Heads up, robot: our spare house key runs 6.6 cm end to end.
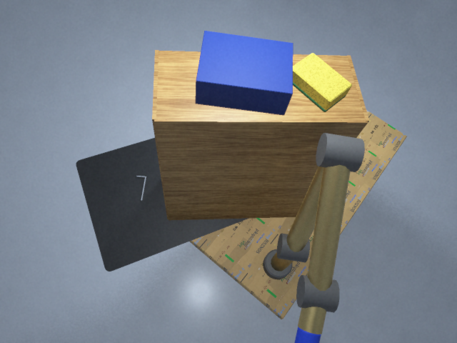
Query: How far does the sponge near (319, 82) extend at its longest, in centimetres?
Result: 10.7 cm.
